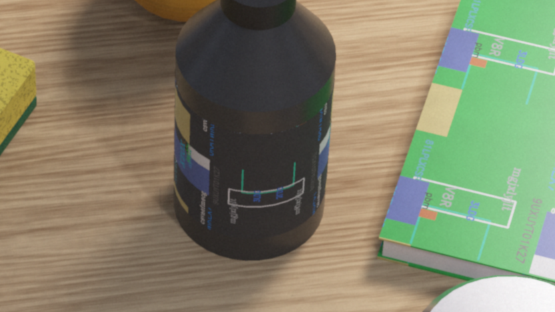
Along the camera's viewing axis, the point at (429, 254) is 114 centimeters out.
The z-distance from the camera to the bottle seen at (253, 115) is 107.5 centimeters.
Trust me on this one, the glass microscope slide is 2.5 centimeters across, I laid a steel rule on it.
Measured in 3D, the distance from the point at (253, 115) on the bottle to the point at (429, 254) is 11.3 centimeters.
